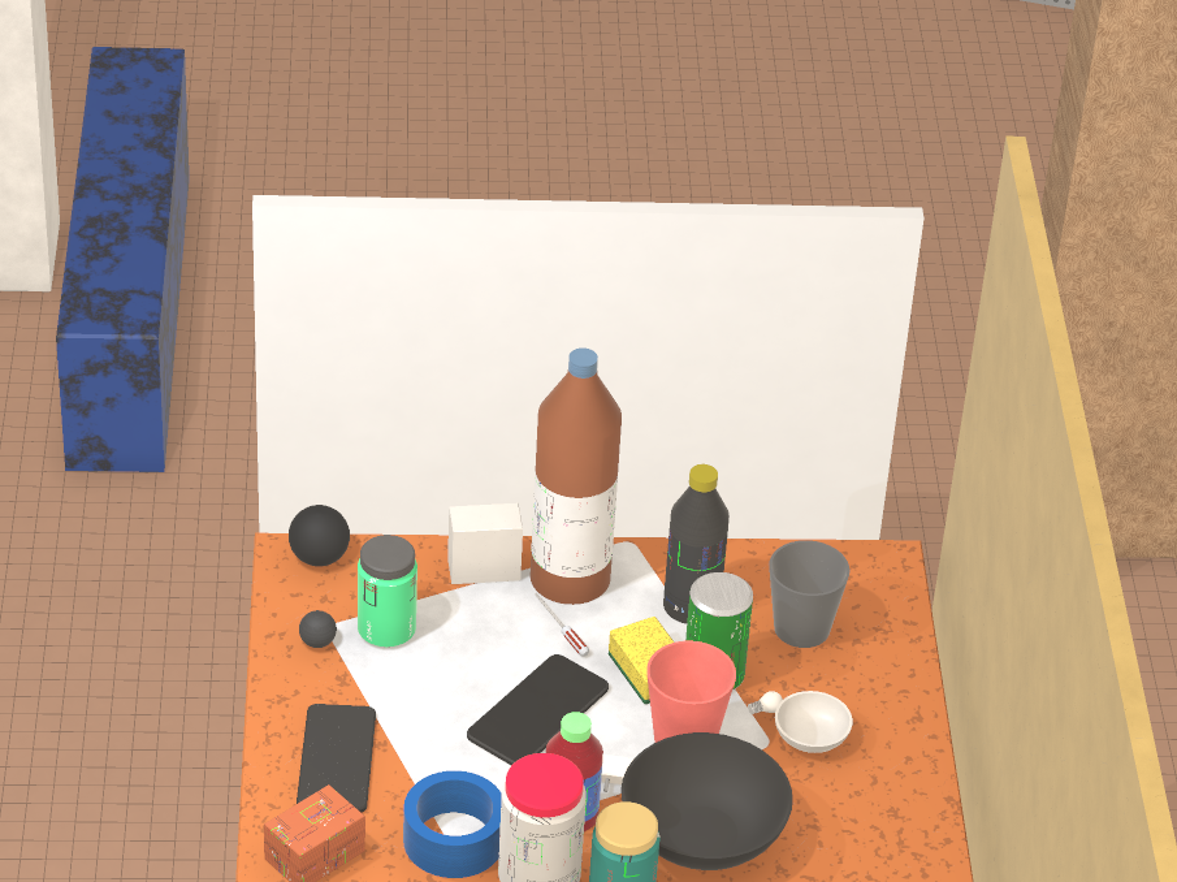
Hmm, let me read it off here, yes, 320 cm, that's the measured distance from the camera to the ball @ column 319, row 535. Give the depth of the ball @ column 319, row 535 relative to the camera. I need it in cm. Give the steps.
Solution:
Distance from the camera = 320.0 cm, as given
Answer: 320.0 cm
